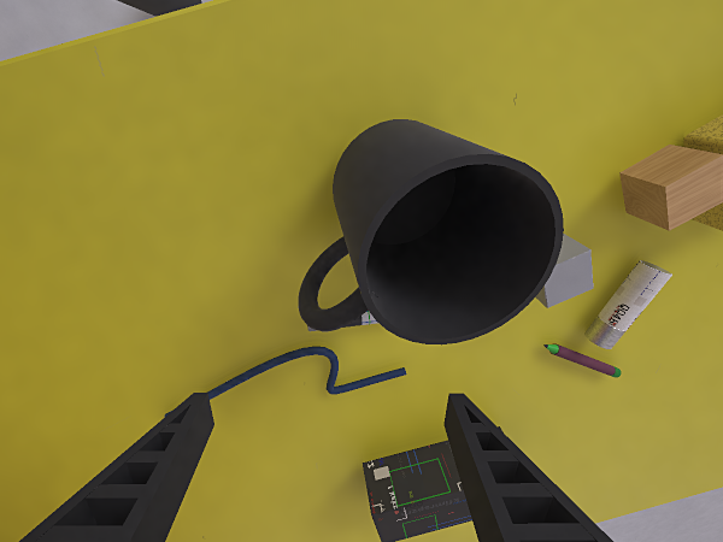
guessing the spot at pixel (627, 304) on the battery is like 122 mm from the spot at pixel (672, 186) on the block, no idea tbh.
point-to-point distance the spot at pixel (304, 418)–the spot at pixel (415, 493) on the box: 119 mm
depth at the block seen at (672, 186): 200 mm
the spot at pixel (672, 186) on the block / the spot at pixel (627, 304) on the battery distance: 99 mm
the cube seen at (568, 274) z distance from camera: 219 mm
